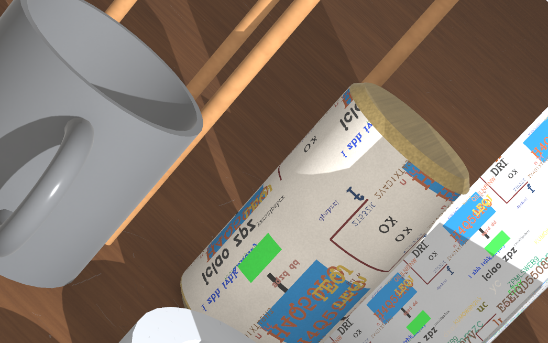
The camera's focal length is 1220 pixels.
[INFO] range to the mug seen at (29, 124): 0.42 m.
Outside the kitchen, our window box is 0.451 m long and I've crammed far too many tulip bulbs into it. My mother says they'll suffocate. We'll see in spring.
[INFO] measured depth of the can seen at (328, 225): 0.488 m.
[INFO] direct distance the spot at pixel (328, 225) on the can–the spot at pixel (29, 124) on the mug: 0.132 m.
